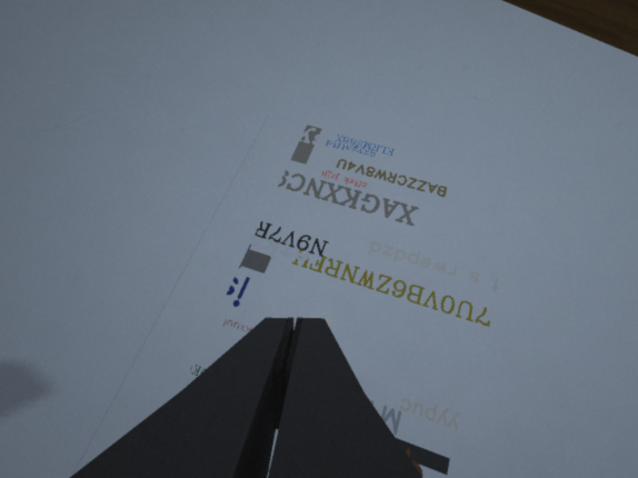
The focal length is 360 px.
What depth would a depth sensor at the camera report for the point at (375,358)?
18.1 centimeters
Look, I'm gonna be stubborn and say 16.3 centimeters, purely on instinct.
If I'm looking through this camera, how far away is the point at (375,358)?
18.1 centimeters
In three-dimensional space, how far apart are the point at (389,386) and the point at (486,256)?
9.2 centimeters
